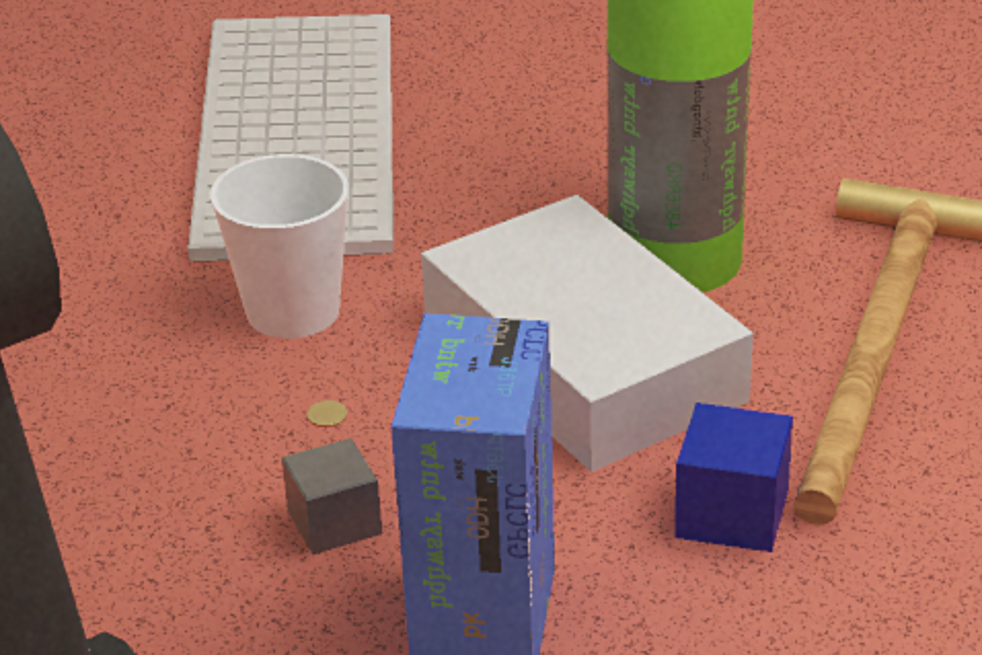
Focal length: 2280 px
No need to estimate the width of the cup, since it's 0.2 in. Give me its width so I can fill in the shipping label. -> I think there's been a mix-up: it looks like 0.2ft, not 0.2 in.
